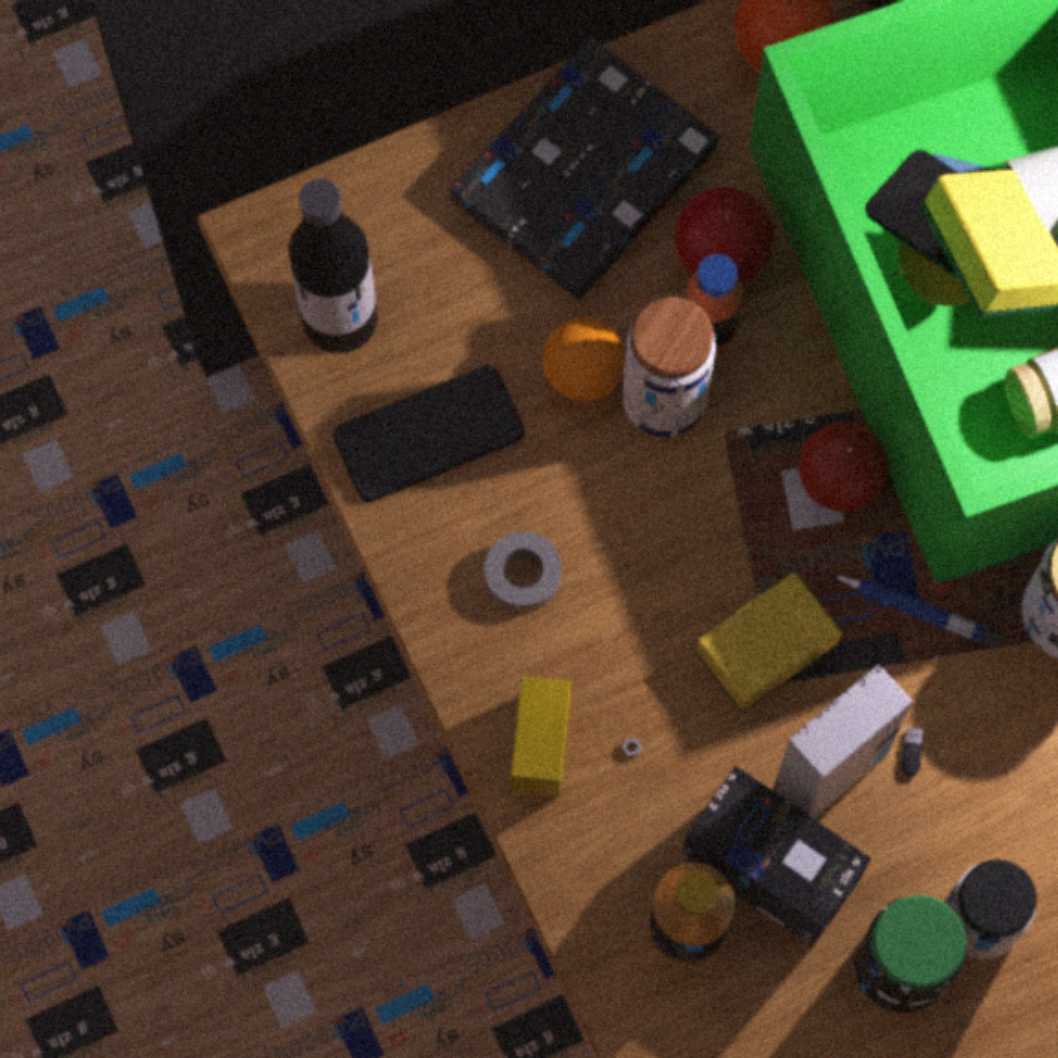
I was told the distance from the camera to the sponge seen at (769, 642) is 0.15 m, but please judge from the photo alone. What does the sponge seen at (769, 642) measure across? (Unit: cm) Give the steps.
Distance ~ 229.3 cm
Edge pixels: (743, 607), (792, 675)
Size in pixels = sqrt((792 - 743)**2 + (675 - 607)**2) = 84 px
Focal length ~ 3000 px
Physical size = distance * size in pixels / focal length = 229.3 * 84 / 3000 = 6.4 cm
